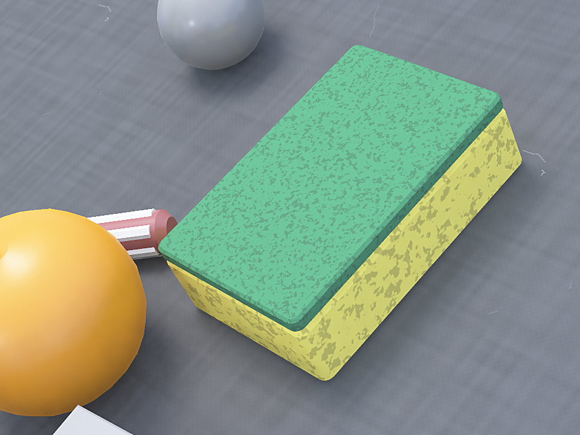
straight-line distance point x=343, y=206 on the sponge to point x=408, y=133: 3.4 cm
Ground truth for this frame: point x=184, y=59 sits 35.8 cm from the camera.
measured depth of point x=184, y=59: 35.8 cm
